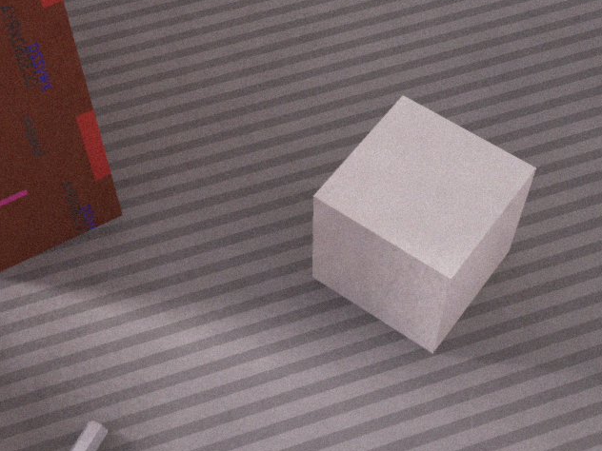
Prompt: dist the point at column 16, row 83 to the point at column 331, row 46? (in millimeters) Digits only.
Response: 182

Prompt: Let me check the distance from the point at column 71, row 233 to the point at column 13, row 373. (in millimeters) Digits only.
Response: 64

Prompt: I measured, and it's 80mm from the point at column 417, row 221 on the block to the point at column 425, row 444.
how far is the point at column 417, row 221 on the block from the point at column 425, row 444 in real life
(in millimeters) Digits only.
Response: 80

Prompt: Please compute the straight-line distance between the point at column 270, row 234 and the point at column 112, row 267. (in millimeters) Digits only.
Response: 63

